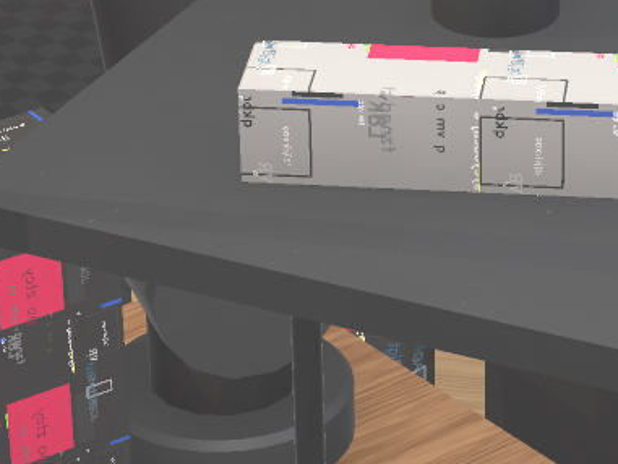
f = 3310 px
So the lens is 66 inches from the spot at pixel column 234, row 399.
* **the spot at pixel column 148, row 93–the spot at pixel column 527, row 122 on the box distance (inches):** 6.9
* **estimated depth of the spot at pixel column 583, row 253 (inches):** 46.5
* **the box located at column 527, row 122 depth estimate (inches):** 47.5
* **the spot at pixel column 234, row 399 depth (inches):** 66
